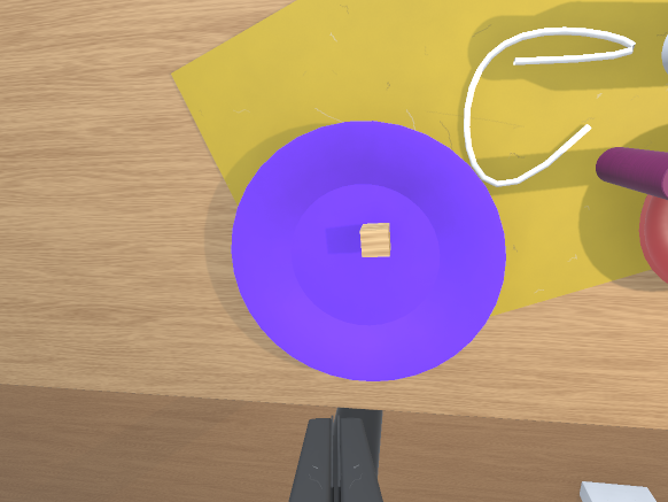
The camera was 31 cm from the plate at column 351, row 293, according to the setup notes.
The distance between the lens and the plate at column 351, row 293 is 31 cm.
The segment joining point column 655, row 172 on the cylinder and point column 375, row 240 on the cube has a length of 16 cm.
